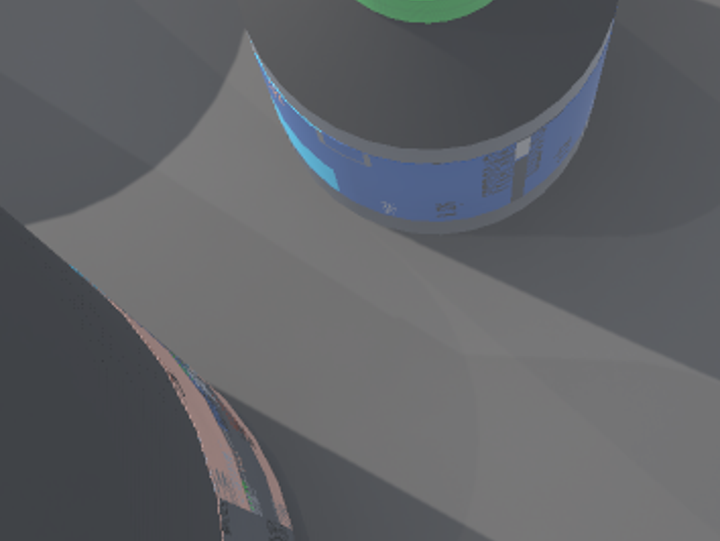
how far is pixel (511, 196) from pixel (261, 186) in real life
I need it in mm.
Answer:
49 millimetres
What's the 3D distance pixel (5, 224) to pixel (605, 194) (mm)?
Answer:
244 millimetres
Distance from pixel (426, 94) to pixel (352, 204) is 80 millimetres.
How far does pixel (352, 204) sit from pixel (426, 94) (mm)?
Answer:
80 millimetres
